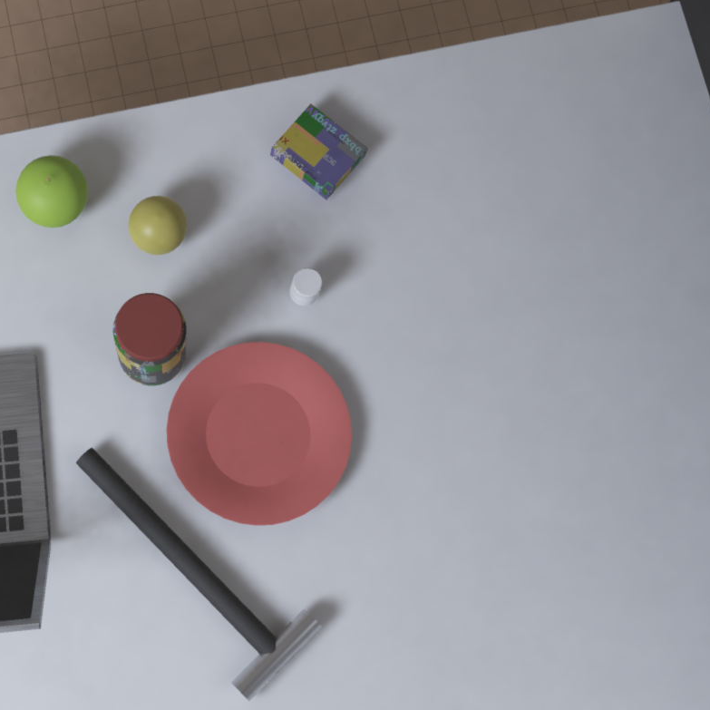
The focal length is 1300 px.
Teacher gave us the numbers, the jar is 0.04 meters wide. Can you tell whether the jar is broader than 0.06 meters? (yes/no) No.
